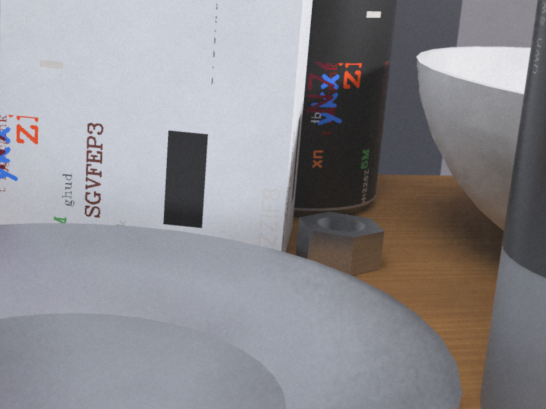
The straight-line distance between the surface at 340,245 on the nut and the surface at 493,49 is 144 millimeters.
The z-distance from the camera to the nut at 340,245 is 322 millimeters.
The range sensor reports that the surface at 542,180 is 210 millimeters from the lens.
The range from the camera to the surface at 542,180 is 210 millimeters.
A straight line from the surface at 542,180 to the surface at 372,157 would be 187 millimeters long.
